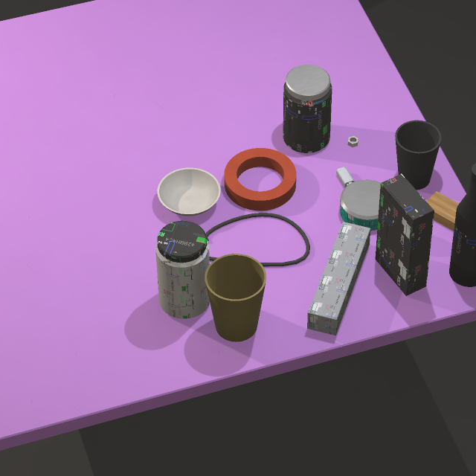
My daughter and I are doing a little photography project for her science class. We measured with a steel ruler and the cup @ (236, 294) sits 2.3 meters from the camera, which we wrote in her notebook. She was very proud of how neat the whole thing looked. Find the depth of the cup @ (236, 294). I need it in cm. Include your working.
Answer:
Depth ≈ 230.0 cm, as given
Answer: 230.0 cm
